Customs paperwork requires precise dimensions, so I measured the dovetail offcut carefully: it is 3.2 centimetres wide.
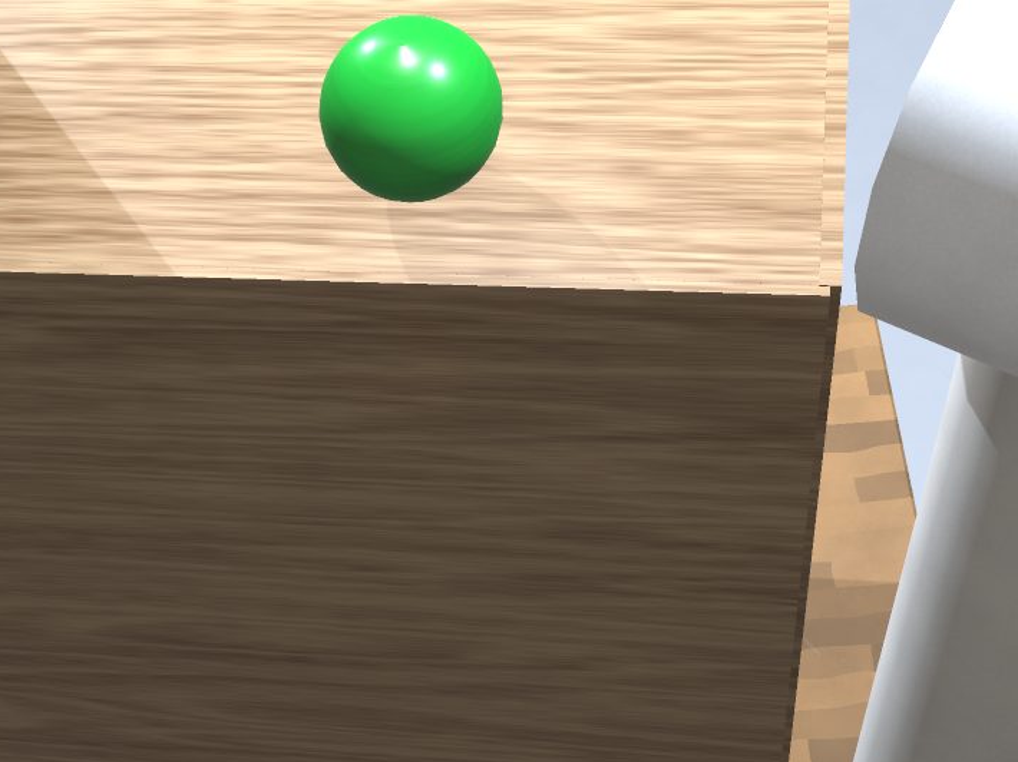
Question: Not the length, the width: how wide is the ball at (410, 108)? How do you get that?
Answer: Distance ≈ 65.4 cm
Edges: (320, 108), (502, 108)
Span in pixels = 502 − 320 = 182 px
Focal length ≈ 2160 px
True span = distance × span in pixels / focal length = 65.4 × 182 / 2160 = 5.5 cm
